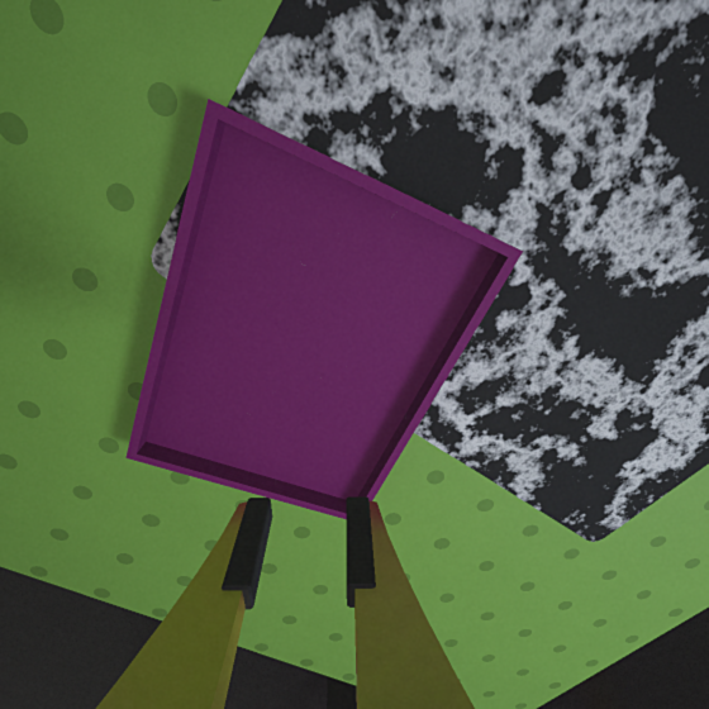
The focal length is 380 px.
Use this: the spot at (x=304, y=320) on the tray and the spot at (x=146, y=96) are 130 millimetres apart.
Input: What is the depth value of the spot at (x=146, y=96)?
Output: The camera sees the spot at (x=146, y=96) at a depth of 176 millimetres.
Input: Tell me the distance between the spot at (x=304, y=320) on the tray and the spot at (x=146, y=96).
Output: The segment joining the spot at (x=304, y=320) on the tray and the spot at (x=146, y=96) has a length of 130 millimetres.
